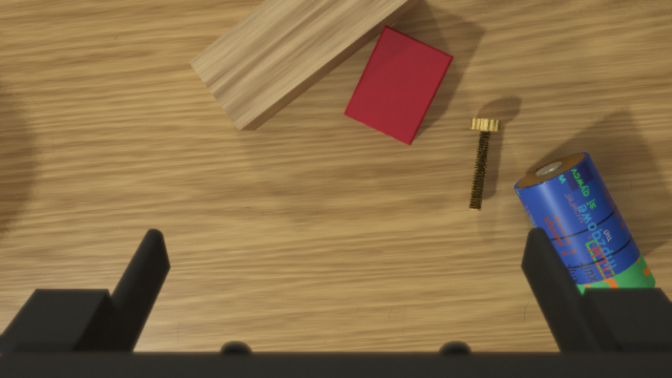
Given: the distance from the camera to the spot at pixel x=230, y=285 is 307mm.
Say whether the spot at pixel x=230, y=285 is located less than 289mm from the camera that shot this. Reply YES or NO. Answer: NO.
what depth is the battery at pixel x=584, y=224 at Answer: That's 247mm.
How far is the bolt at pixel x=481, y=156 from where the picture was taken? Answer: The depth is 276mm.
